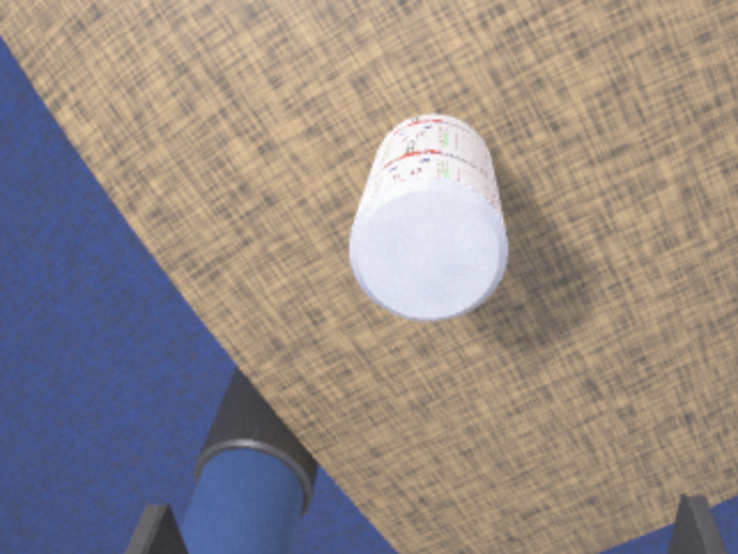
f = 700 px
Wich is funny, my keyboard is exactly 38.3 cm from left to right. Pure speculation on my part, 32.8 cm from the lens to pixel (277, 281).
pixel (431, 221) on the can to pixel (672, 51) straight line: 18.7 cm
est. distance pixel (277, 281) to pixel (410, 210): 17.7 cm
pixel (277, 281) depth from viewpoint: 43.8 cm
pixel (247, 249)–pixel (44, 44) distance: 18.1 cm
